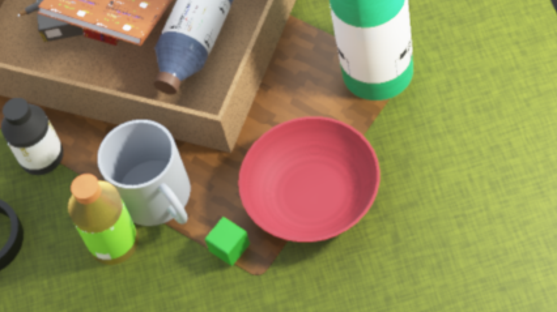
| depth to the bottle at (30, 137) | 1.6 meters |
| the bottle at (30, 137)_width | 0.05 meters |
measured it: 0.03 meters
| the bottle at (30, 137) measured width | 0.03 meters |
